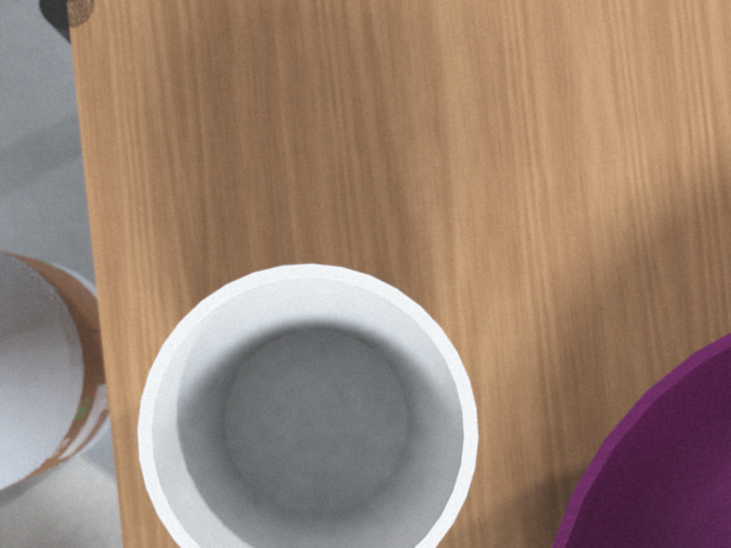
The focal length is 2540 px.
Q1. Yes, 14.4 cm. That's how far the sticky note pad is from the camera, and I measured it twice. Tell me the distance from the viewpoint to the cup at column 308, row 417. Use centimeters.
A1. 64.9

